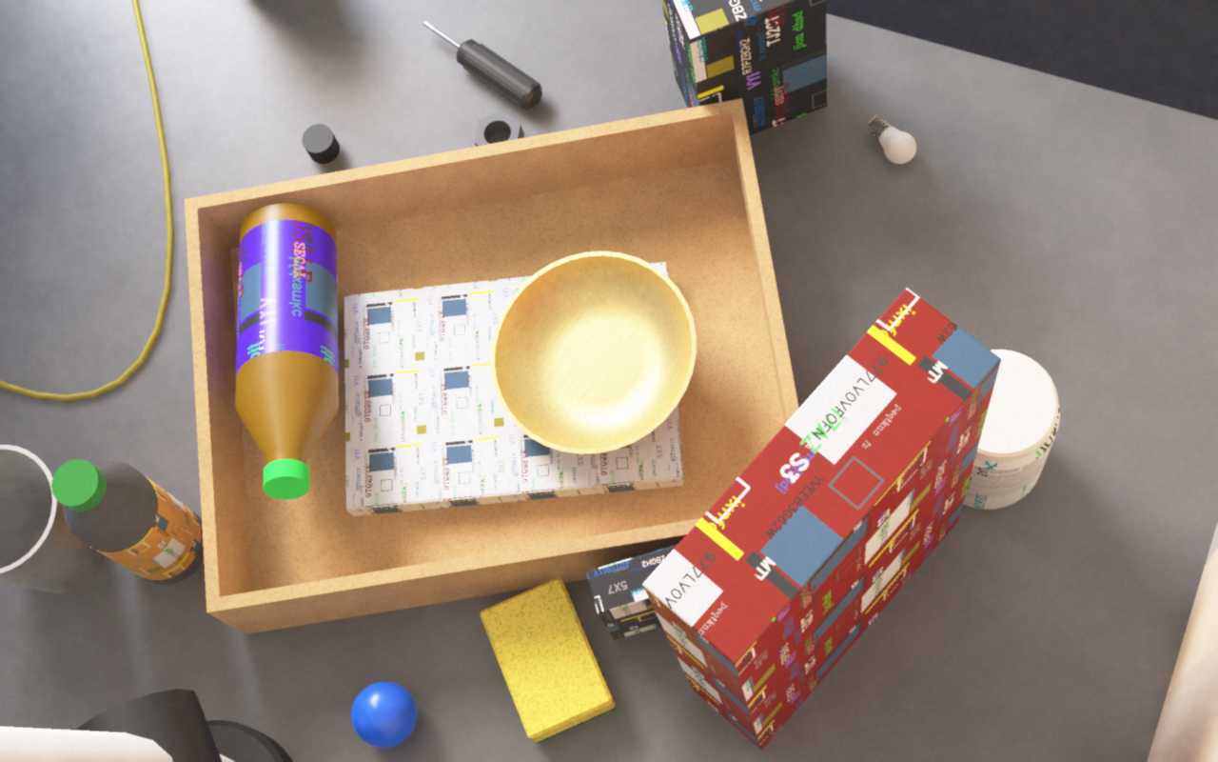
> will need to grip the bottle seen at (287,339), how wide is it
6.6 cm, roughly.
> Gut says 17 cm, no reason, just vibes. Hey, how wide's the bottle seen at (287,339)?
Approximately 6.6 cm.
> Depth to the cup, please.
The depth is 122.2 cm.
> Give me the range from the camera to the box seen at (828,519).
83.6 cm or so.
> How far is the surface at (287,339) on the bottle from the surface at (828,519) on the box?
That's roughly 46.1 cm.
